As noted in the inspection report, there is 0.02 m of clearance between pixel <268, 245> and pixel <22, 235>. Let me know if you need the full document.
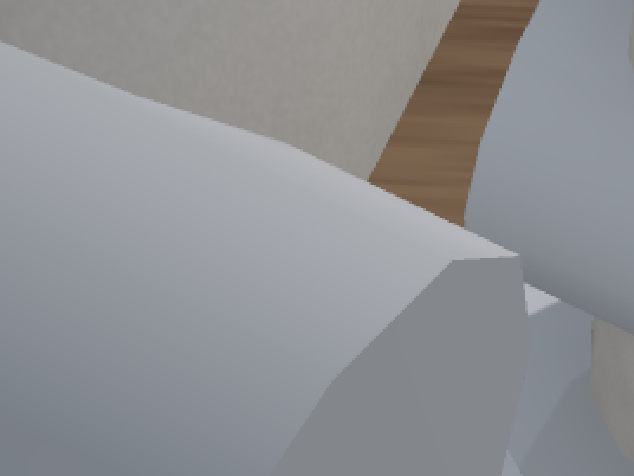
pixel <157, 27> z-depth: 0.375 m
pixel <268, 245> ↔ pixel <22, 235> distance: 0.02 m
